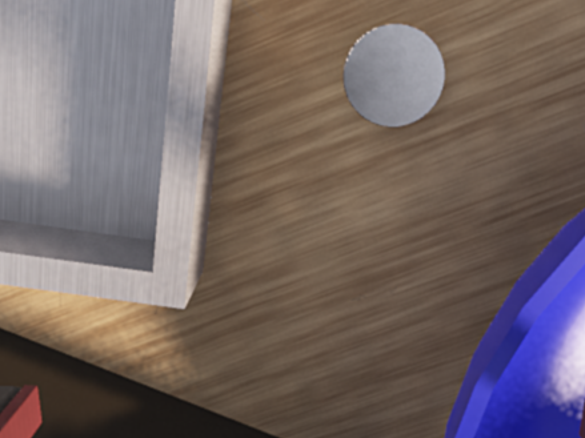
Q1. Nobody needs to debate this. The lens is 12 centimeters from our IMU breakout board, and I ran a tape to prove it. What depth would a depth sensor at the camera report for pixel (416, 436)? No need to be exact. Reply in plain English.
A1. That's 16 centimeters.

